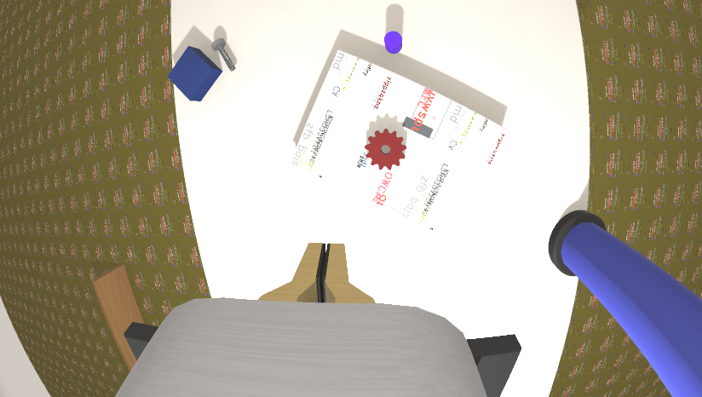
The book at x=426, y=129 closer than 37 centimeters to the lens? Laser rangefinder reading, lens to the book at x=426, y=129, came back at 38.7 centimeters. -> no
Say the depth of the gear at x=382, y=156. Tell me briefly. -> It's 38.6 centimeters away.
